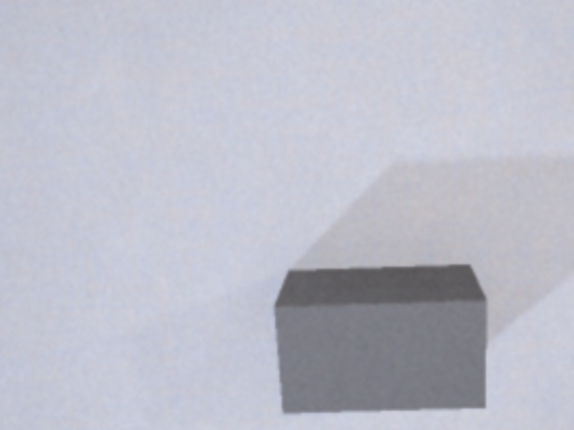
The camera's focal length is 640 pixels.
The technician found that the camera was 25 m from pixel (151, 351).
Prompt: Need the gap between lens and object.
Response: About 25cm, going by the photo. Is 25 m a typo?

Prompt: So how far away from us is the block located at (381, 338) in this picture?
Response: 19.8cm

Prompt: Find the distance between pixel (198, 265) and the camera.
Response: 23.9cm

